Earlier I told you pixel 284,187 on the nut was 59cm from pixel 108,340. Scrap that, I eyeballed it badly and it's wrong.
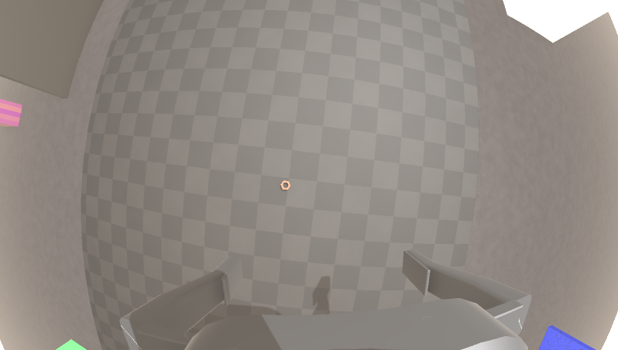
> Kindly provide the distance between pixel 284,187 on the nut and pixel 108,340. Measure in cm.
Approximately 45.2cm
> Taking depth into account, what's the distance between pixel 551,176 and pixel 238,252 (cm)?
Approximately 176.7cm
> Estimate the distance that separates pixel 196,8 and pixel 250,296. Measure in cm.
Approximately 41.9cm
